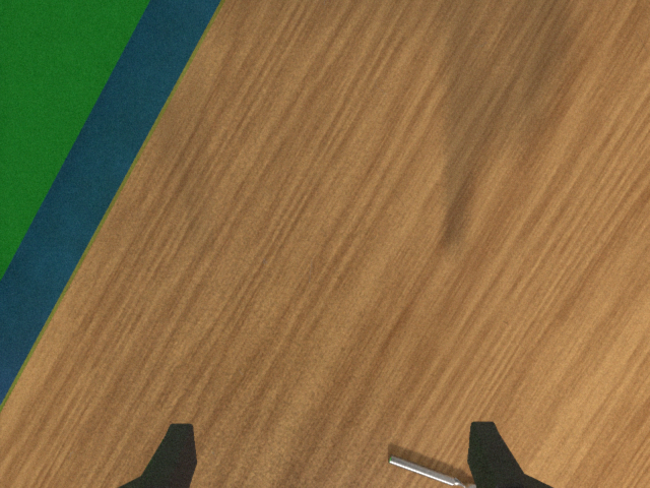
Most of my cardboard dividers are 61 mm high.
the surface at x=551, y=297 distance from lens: 180 mm
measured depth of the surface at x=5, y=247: 863 mm
